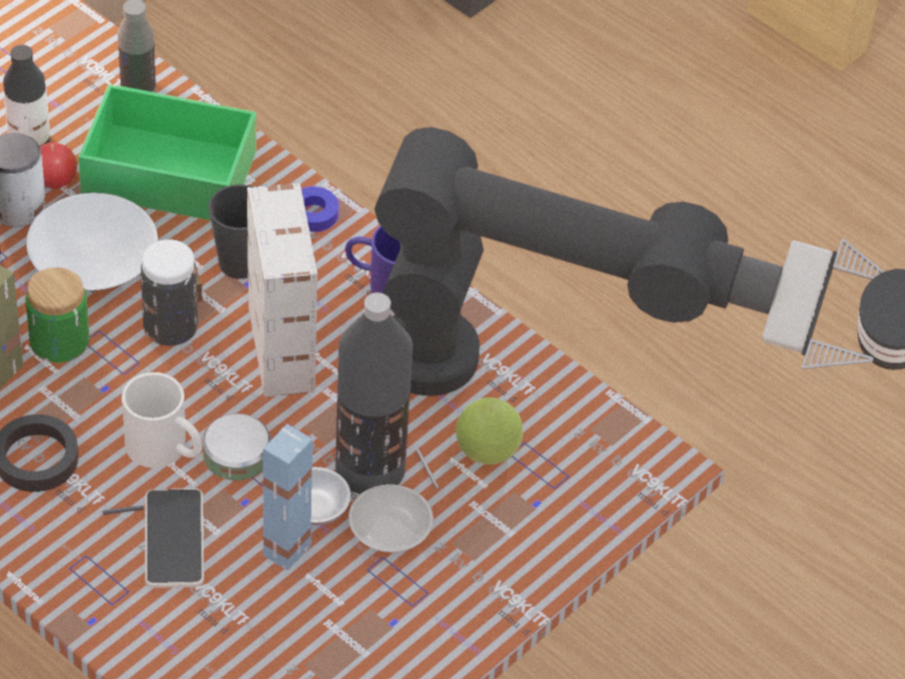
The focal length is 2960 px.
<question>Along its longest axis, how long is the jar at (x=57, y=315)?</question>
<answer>about 0.12 meters</answer>
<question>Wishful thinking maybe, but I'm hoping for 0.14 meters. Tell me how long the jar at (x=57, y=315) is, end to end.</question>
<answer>about 0.12 meters</answer>
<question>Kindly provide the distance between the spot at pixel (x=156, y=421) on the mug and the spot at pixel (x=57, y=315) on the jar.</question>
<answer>about 0.21 meters</answer>
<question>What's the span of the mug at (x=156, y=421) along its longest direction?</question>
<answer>about 0.12 meters</answer>
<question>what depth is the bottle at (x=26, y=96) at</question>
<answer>about 3.92 meters</answer>
